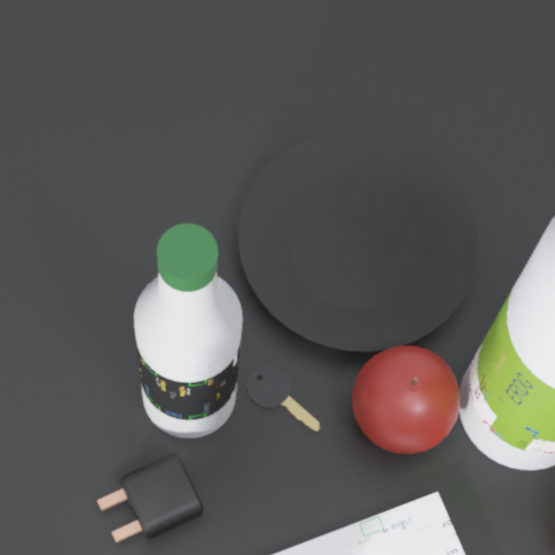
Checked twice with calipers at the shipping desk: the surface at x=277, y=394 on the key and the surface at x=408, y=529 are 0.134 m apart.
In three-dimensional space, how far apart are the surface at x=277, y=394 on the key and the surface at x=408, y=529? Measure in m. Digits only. 0.134
